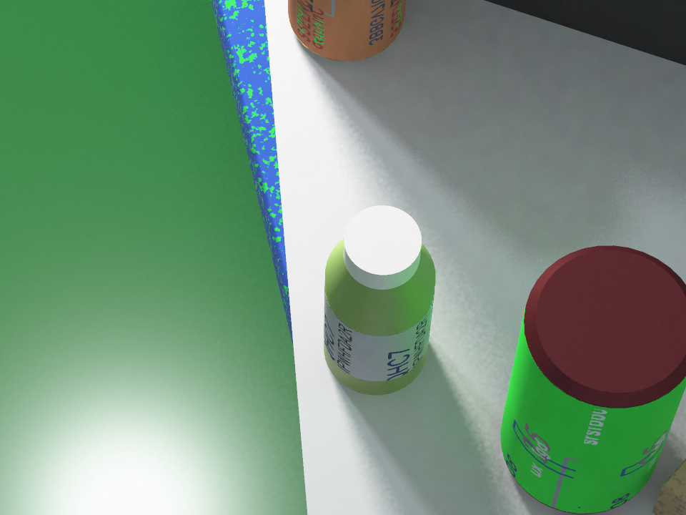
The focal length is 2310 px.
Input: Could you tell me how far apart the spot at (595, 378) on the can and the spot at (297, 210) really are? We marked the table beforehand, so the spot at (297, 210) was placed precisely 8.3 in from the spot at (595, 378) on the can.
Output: 8.3 in
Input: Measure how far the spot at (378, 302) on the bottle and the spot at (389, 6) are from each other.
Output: 6.6 in
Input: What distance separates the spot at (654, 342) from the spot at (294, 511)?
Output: 38.7 in
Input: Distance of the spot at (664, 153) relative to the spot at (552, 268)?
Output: 7.1 in
